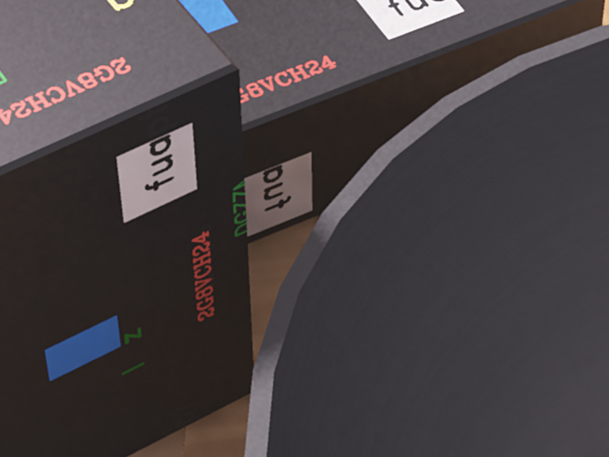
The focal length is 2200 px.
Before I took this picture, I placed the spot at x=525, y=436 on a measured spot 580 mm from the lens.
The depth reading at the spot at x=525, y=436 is 580 mm.
